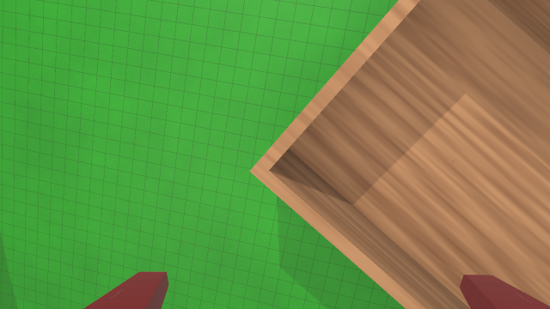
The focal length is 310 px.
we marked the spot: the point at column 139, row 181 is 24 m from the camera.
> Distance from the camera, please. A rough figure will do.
Roughly 24 cm. The 24 m figure must have the wrong number or unit.
